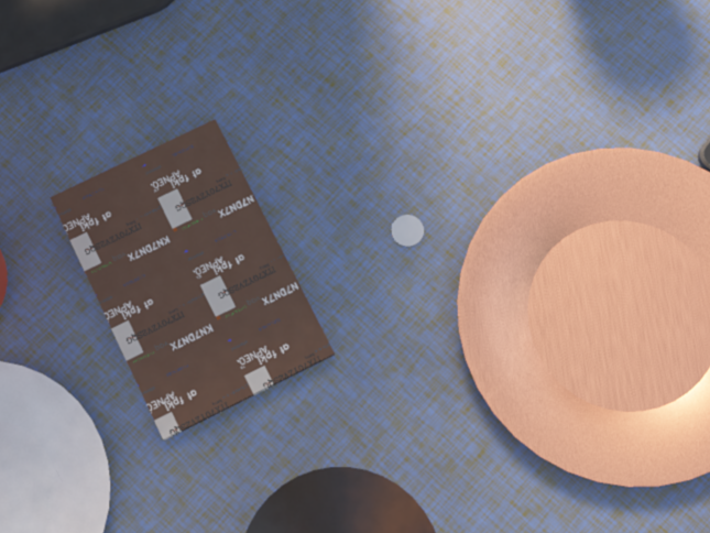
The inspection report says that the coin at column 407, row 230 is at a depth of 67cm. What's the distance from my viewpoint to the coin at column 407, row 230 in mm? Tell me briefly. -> It's 670mm, as stated.
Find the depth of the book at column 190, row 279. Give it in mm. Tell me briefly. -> 652mm.
